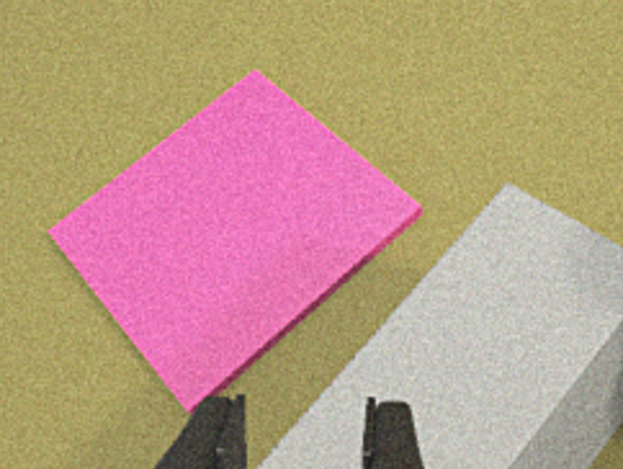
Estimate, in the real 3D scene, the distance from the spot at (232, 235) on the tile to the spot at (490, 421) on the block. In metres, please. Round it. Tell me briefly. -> Around 0.15 metres.
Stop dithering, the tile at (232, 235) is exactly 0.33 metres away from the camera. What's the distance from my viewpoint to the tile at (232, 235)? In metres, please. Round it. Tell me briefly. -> Using the given value, 0.33 metres.
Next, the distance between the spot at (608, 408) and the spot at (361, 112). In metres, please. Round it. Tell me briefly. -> 0.16 metres
